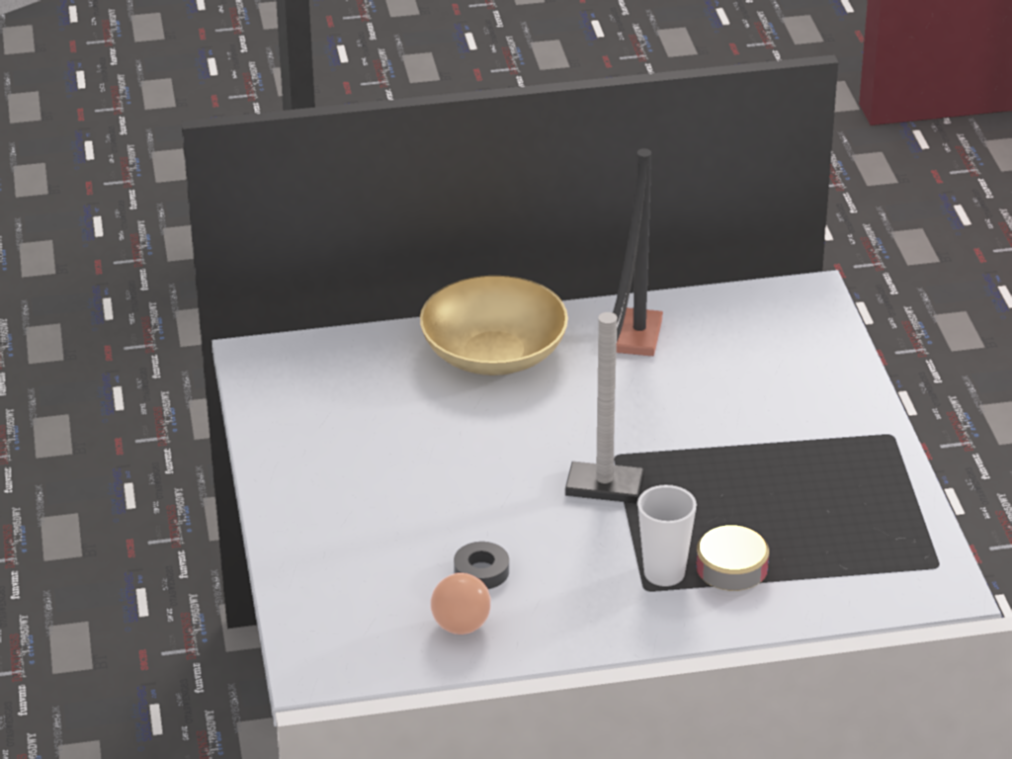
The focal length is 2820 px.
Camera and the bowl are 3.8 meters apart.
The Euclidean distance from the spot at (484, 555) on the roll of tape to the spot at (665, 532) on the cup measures 0.24 meters.
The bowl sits 3.8 meters from the camera.
